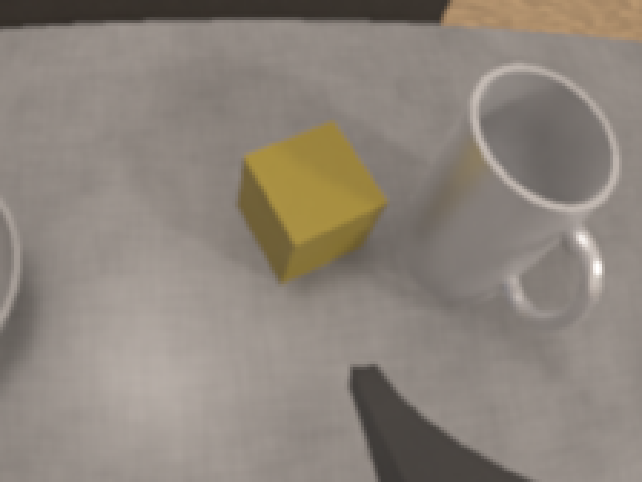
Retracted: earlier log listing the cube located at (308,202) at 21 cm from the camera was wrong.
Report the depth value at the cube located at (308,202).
Estimated at 28.2 cm.

